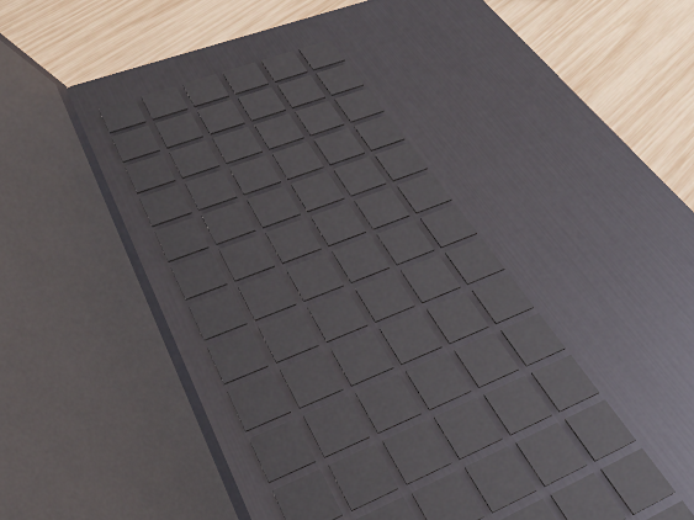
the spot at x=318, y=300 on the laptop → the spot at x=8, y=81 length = 14 centimetres.
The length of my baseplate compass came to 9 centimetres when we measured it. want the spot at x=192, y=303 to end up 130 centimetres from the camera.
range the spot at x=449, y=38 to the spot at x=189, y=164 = 14 centimetres.
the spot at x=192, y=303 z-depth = 29 centimetres.
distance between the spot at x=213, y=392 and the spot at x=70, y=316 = 6 centimetres.
